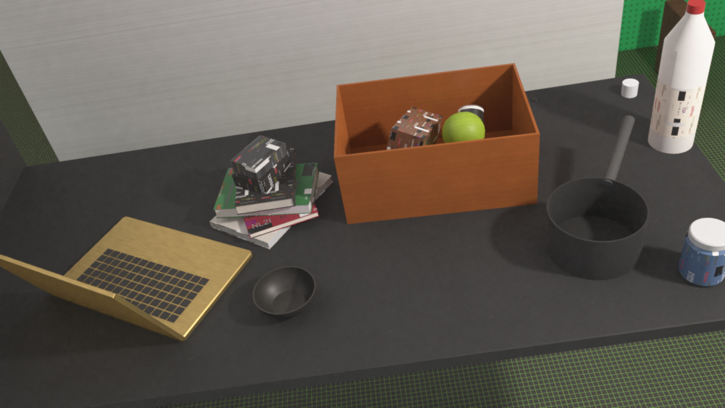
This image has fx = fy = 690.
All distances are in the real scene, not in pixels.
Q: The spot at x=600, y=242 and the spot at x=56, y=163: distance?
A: I get 1300 millimetres.
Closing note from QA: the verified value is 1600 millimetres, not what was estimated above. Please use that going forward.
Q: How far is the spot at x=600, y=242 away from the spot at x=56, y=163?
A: It's 1600 millimetres.
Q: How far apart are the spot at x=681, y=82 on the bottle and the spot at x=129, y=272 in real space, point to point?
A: 1392 millimetres
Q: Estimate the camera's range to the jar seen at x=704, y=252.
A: 1364 millimetres.
